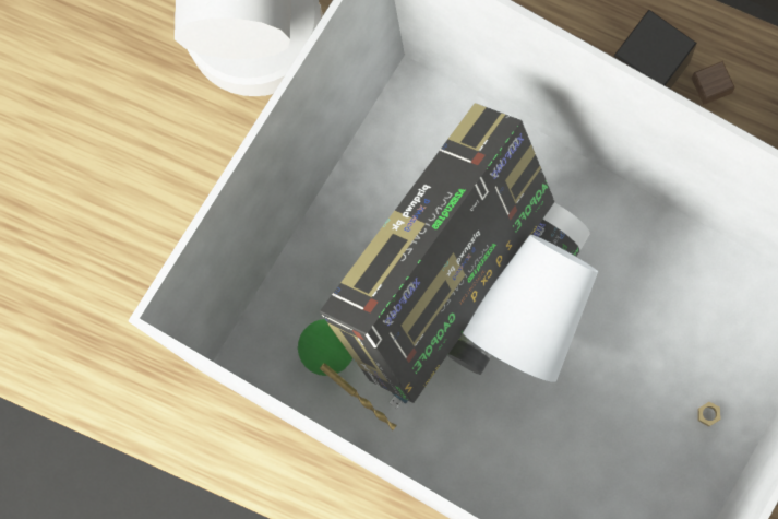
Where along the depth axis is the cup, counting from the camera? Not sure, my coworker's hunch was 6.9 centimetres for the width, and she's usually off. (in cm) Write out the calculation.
Physical size ≈ 6.3 cm
Edge pixels: (494, 284), (575, 328)
Size in pixels = sqrt((575 - 494)^2 + (328 - 284)^2) = 92 px
Focal length ≈ 1470 px
Distance from the camera = focal length * physical size / size in pixels = 1470 * 6.3 / 92 = 100.7 cm
